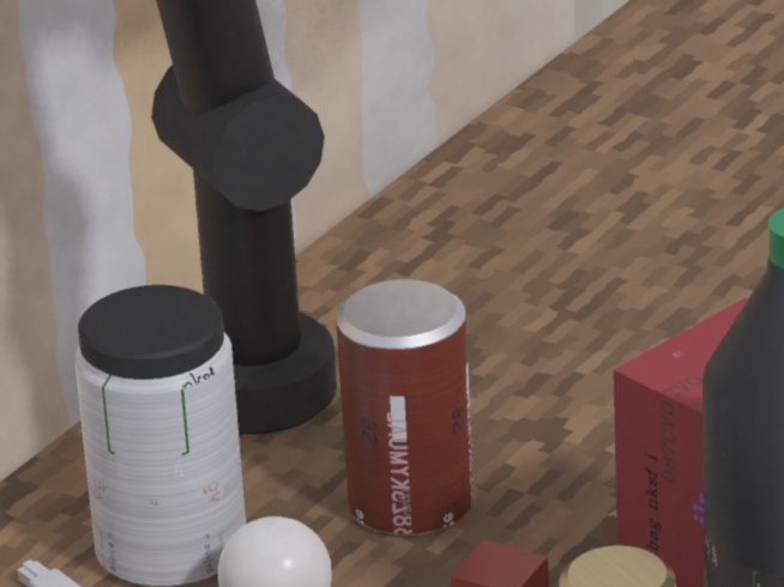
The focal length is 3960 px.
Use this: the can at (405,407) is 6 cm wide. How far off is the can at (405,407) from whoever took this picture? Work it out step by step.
Actual span ≈ 6.0 cm (as stated)
Endpoints: (342, 411), (469, 405)
Span in the image = √((469 - 342)² + (411 - 405)²) = 127 px
Depth = focal length × actual span / span in the image = 3960 × 6.0 / 127 = 187.1 cm
